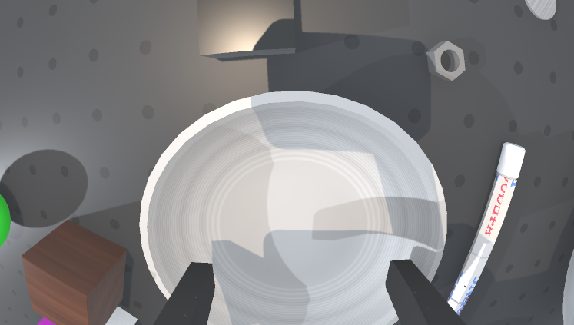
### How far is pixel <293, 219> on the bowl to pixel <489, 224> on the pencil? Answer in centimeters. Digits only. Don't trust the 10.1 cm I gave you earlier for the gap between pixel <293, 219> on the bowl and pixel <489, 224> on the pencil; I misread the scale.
8.8

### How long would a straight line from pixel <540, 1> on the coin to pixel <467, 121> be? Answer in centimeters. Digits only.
7.3

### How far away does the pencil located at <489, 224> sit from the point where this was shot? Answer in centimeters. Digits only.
11

